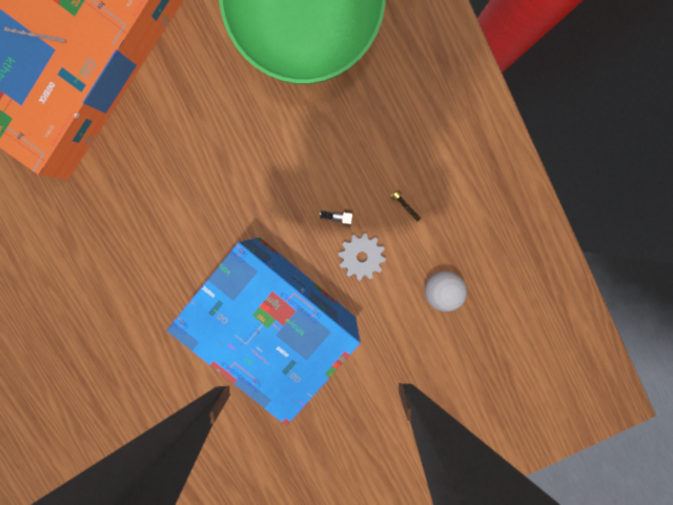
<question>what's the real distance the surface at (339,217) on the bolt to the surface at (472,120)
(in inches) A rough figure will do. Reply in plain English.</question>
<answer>Just about 7 inches.</answer>
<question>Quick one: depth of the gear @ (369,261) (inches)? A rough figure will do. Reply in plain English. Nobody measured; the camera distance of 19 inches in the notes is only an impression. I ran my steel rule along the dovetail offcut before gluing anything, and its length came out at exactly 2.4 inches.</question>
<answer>It's roughly 13 inches from the lens.</answer>
